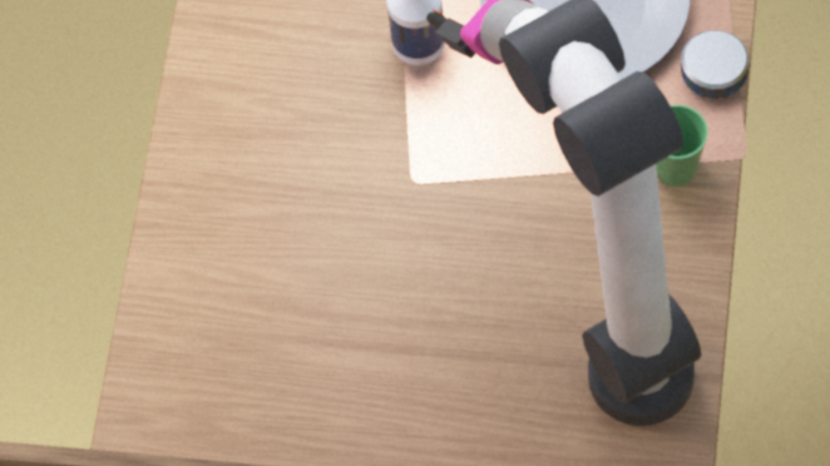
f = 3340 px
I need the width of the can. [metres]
around 0.08m
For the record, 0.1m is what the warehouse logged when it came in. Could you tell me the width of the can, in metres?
0.1m
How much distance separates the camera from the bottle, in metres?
around 4.96m
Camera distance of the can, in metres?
around 5.03m
